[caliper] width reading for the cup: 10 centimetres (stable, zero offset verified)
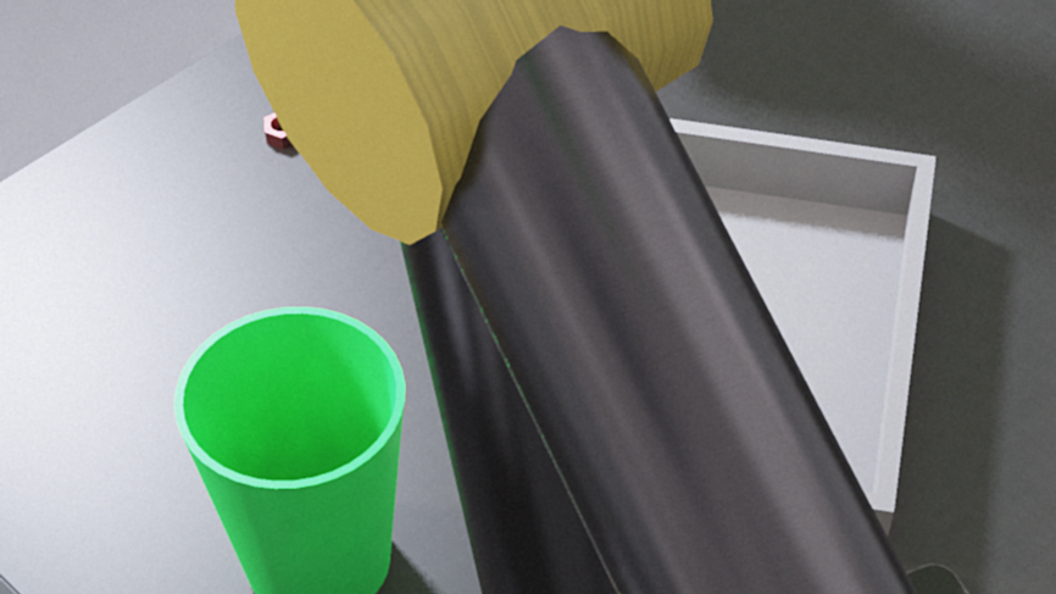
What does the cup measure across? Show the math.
Real span = 10.0 cm (as stated)
So the width is 10.0 cm.
